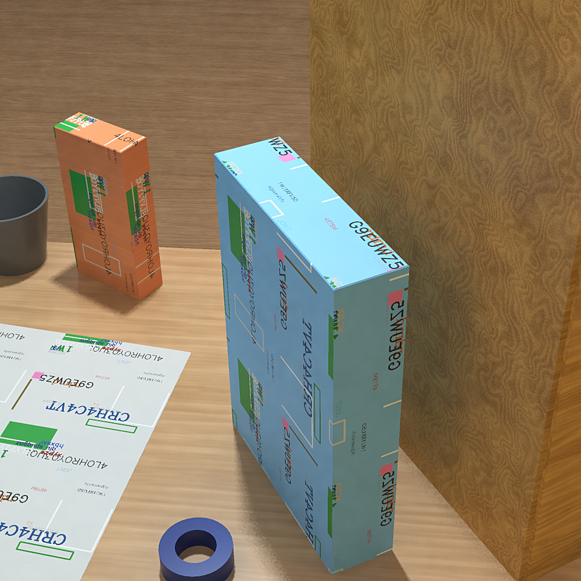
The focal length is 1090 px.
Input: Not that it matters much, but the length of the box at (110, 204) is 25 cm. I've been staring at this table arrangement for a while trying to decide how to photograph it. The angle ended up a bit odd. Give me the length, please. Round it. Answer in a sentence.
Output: It's 25 cm long.
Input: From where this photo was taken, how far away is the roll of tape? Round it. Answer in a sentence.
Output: The depth is 117 cm.
